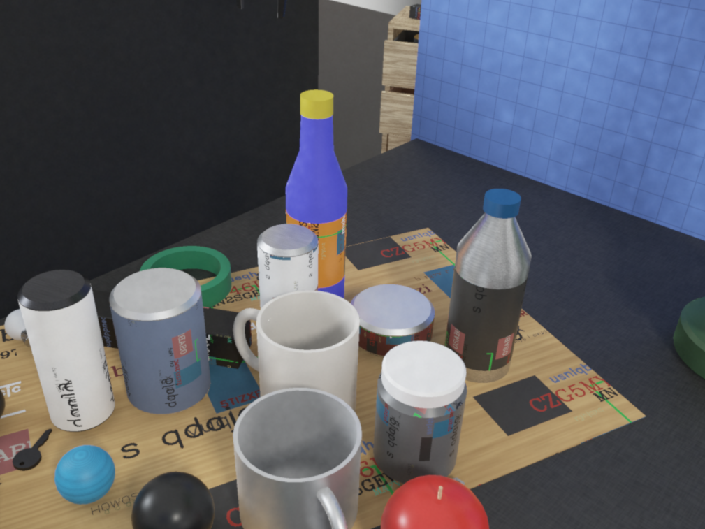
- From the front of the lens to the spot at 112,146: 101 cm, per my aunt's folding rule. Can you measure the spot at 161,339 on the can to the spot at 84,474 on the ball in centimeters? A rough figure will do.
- It comes to 11 cm.
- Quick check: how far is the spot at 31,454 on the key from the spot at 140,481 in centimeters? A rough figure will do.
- Straight line: 9 cm.
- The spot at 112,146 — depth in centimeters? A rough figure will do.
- It's 101 cm, as stated.
